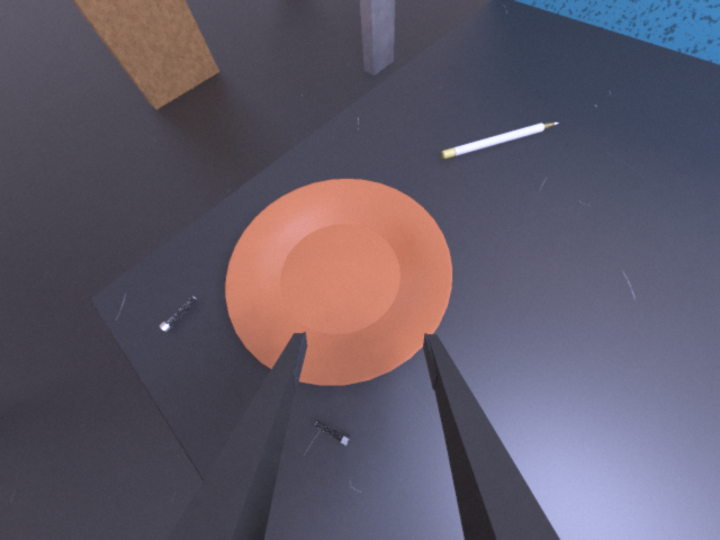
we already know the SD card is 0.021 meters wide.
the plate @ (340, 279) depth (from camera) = 0.275 meters
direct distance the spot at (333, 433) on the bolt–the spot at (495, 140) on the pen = 0.332 meters
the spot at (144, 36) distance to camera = 1.368 meters
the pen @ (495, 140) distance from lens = 0.33 meters
